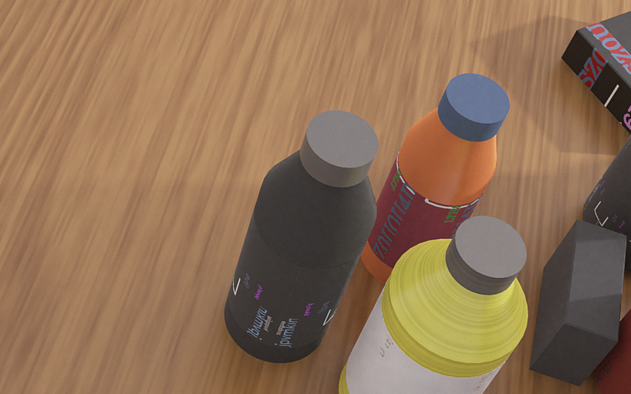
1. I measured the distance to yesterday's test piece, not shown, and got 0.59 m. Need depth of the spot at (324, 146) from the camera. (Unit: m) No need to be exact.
roughly 0.46 m
